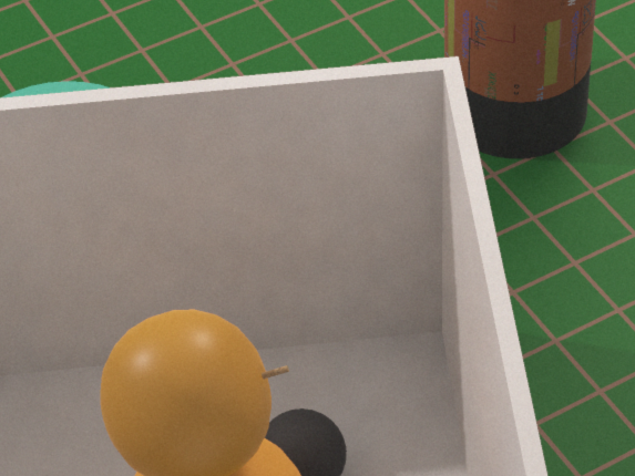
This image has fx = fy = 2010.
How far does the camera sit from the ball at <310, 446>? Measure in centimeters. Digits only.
87
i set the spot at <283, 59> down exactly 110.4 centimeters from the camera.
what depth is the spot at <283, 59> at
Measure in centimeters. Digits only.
110.4
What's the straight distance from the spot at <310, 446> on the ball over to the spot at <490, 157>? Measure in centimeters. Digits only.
23.8
